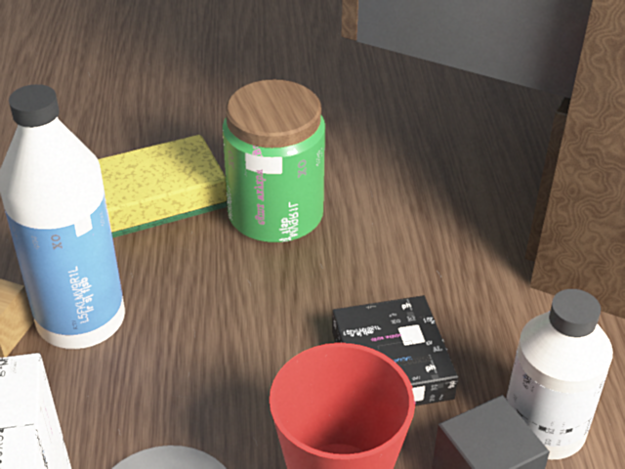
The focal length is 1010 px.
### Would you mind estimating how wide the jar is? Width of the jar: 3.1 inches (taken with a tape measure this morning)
3.1 inches

